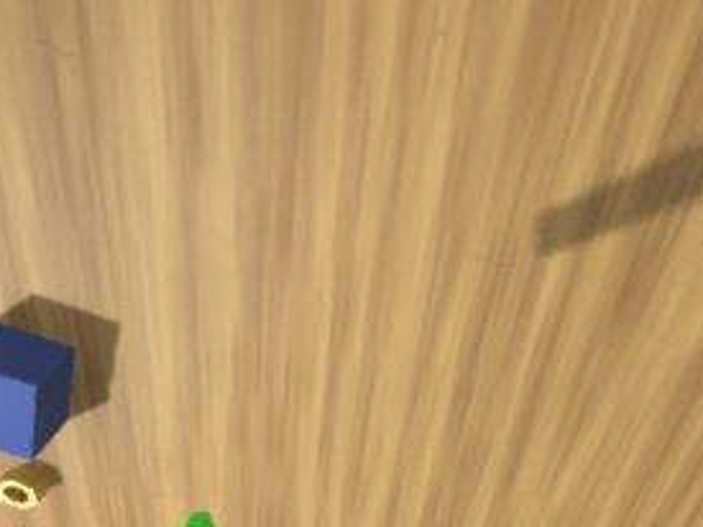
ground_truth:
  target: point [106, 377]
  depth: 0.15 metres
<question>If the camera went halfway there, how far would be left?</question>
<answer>0.075 metres.</answer>
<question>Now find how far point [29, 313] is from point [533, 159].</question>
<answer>~0.111 metres.</answer>
